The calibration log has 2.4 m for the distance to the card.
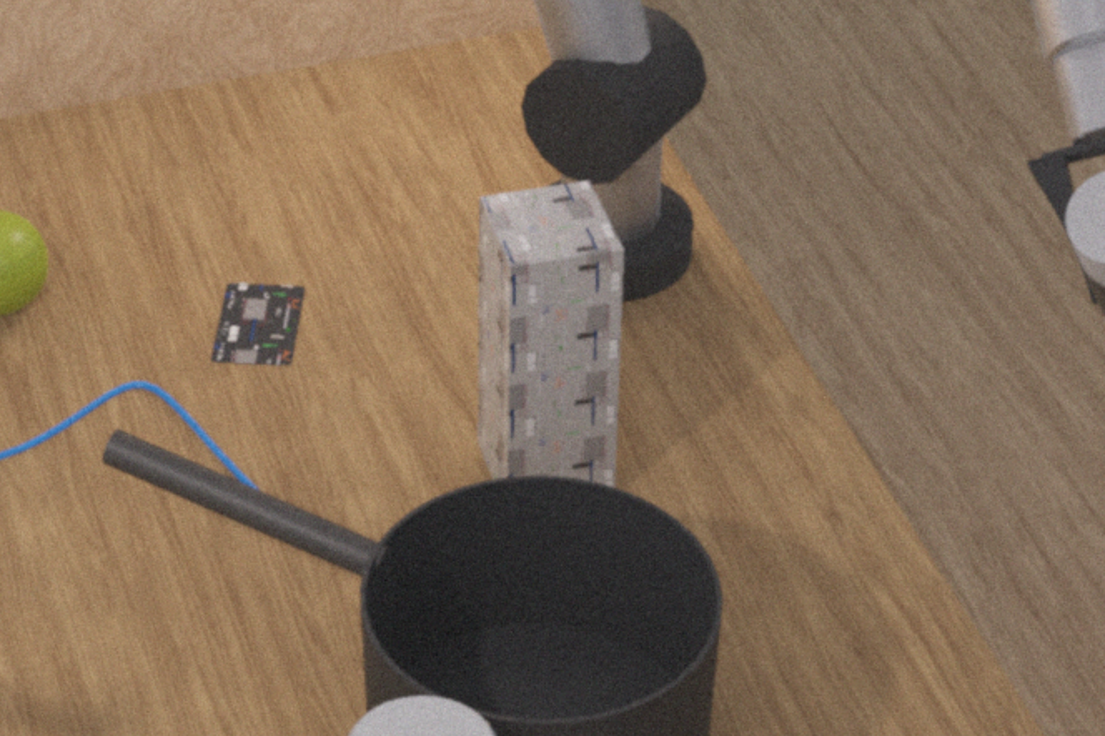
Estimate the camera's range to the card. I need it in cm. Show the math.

Distance ≈ 240.0 cm (your figure)
There's nothing to calculate: the depth is 240.0 cm.
